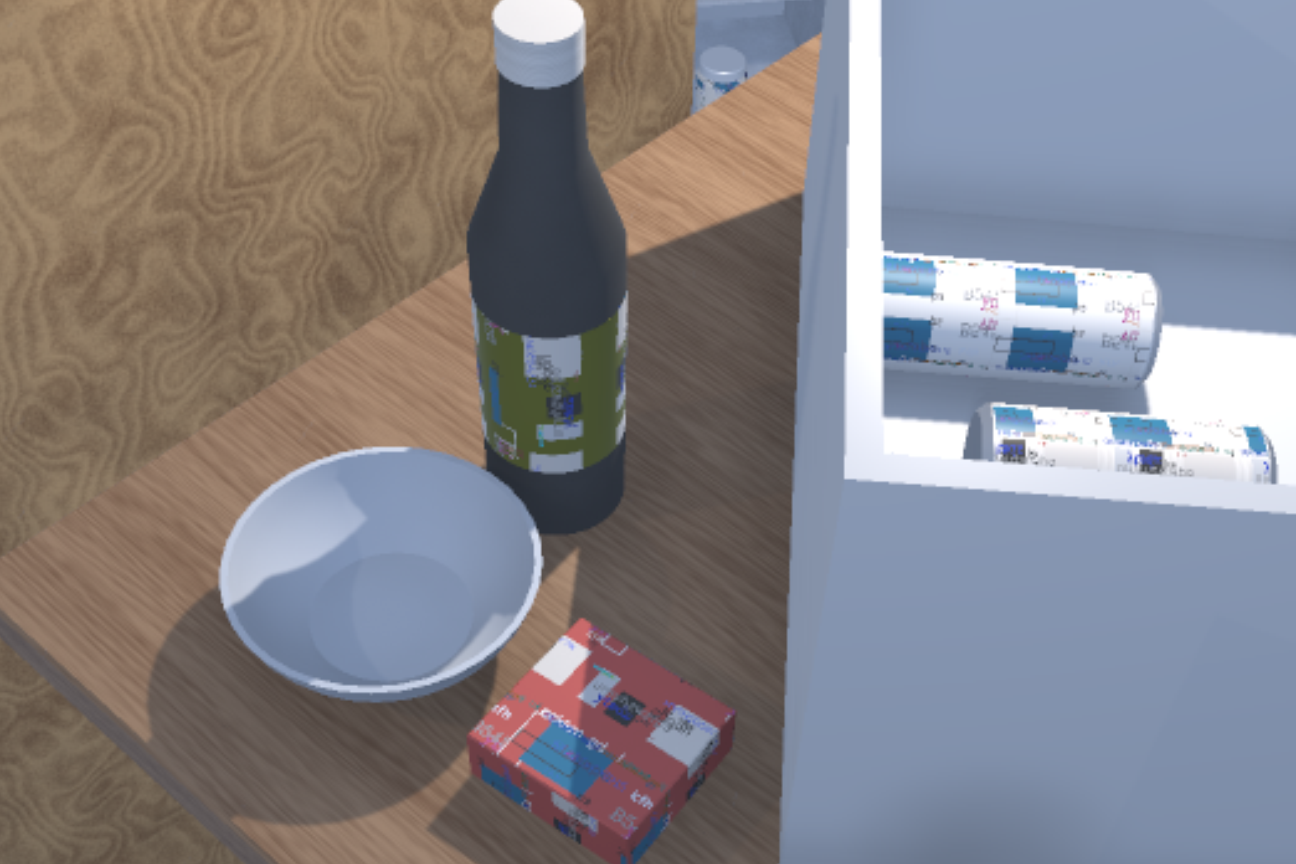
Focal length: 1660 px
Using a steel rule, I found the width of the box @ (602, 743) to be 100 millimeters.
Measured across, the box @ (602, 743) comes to 100 millimeters.
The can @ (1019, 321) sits 950 millimeters from the camera.
